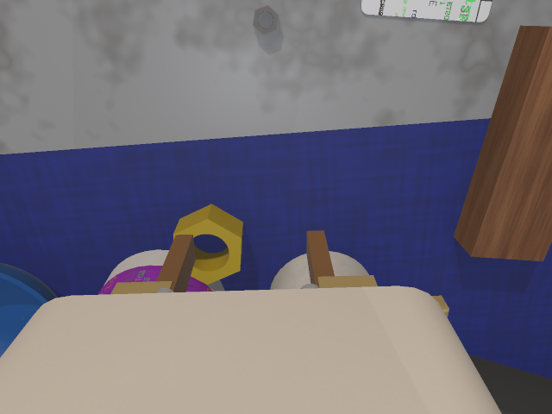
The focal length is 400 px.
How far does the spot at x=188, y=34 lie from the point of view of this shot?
The distance from the camera to the spot at x=188, y=34 is 17cm.
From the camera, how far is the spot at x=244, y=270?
The spot at x=244, y=270 is at a depth of 22cm.
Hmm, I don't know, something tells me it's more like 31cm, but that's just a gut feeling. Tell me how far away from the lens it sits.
Along the camera's viewing axis, the spot at x=244, y=270 is 22cm out.
